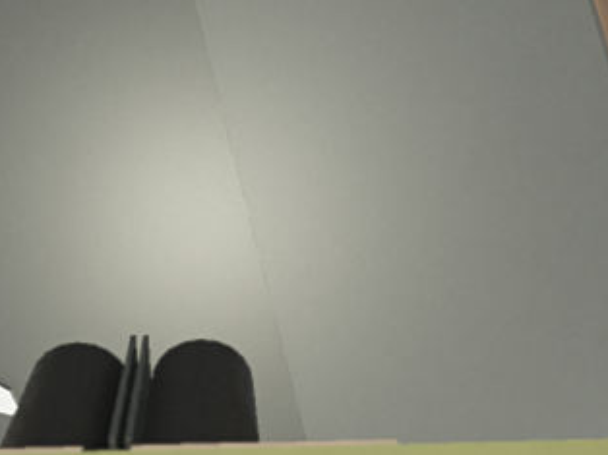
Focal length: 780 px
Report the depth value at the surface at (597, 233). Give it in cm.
17 centimetres

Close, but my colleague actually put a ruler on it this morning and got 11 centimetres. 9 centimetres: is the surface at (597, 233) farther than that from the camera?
Yes

